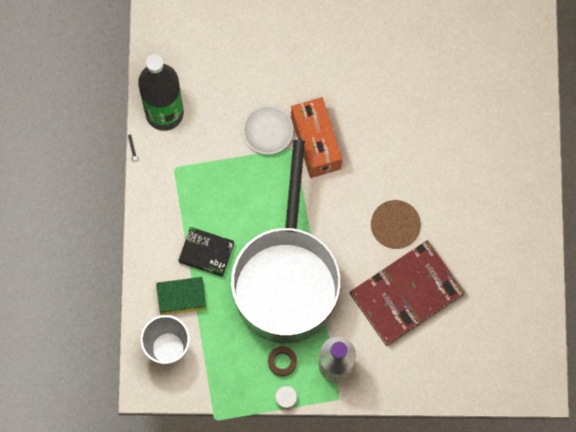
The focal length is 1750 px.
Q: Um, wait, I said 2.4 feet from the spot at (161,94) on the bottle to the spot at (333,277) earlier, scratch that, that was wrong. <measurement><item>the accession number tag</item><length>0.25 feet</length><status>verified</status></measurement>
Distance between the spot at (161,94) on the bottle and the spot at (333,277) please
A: Approx. 1.6 feet.
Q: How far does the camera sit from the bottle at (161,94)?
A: Approx. 10.6 feet.
